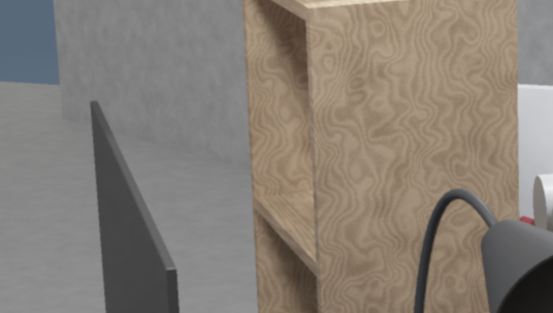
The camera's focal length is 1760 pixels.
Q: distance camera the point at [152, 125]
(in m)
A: ~6.56 m
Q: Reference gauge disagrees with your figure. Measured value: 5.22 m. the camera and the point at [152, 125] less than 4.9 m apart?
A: No
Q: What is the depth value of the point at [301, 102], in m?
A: ~1.66 m
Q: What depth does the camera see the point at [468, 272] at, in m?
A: ~1.49 m
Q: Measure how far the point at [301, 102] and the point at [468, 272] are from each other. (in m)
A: ~0.27 m
